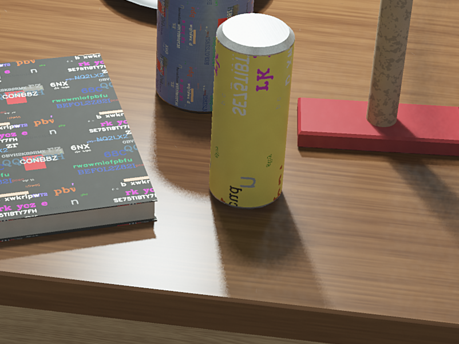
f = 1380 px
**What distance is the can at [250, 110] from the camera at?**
0.93 m

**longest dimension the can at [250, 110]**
0.14 m

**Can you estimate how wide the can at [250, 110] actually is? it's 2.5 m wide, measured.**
That 2.5 m doesn't fit this picture. I'd estimate 0.05 m.

